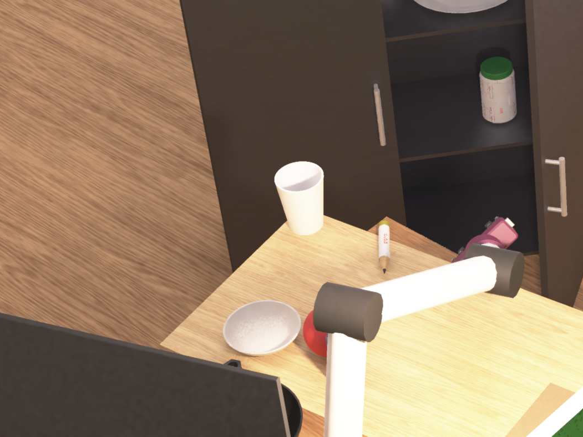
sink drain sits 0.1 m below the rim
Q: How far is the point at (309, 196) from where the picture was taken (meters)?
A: 2.95 m.
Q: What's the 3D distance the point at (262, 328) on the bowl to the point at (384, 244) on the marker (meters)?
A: 0.25 m.
